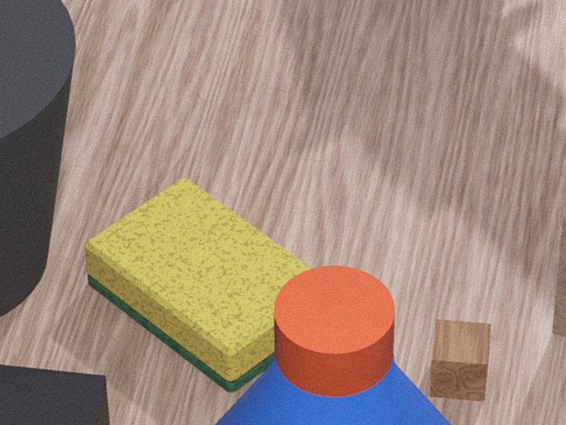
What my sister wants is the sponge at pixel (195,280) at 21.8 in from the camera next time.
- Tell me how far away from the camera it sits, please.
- 41 in
